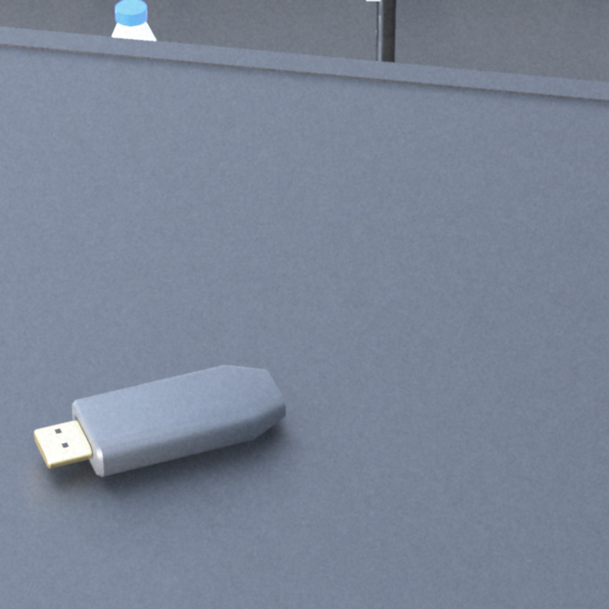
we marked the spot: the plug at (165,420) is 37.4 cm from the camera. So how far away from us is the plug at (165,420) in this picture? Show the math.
Depth ≈ 37.4 cm (as stated)
Answer: 37.4 cm
